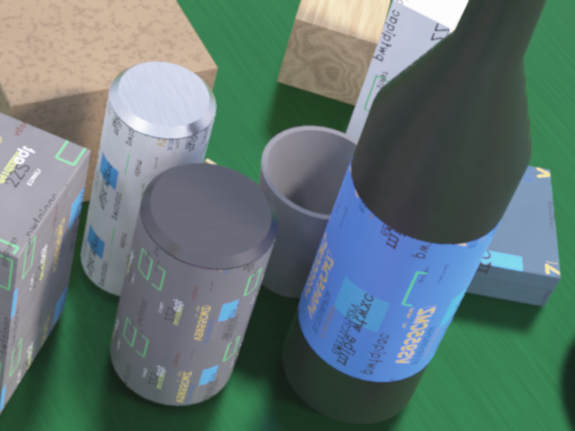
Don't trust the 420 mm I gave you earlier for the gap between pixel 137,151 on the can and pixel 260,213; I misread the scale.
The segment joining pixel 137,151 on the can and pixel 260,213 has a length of 69 mm.
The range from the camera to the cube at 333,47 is 889 mm.
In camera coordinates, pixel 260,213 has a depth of 672 mm.
